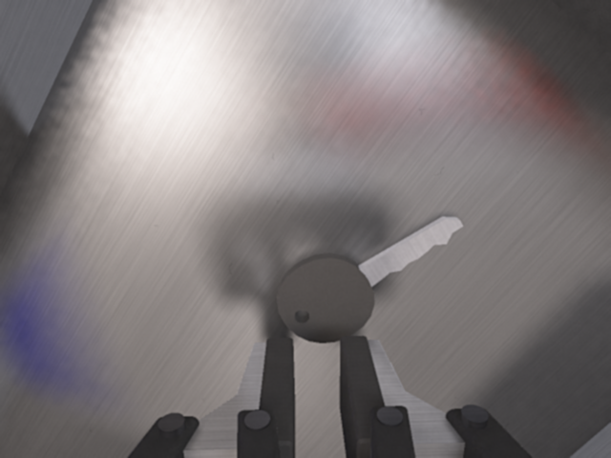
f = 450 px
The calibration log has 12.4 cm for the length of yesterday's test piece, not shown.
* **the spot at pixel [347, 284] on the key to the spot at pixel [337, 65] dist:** 5.2 cm
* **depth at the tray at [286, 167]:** 10.5 cm
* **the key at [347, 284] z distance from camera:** 11.3 cm
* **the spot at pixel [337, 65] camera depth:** 9.7 cm
